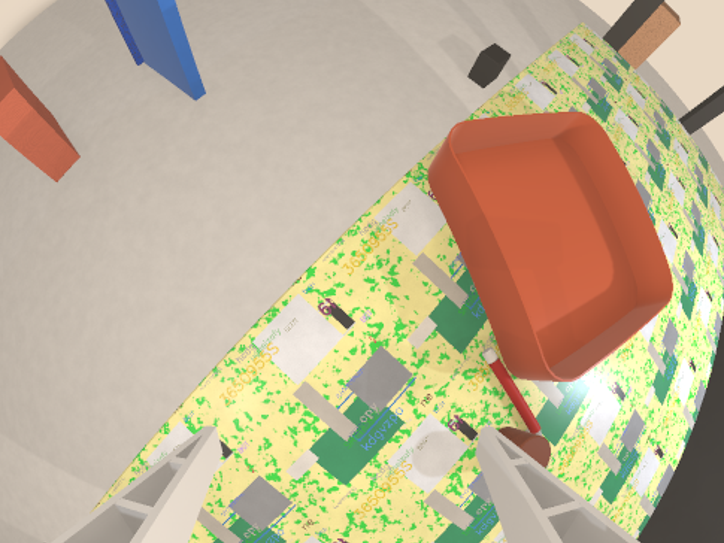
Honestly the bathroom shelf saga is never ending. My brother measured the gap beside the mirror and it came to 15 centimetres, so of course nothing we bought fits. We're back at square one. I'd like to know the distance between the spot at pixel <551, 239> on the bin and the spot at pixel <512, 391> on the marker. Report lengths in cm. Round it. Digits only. 19
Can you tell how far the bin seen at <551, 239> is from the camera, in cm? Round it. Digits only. 37
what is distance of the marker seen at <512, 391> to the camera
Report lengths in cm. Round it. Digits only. 30
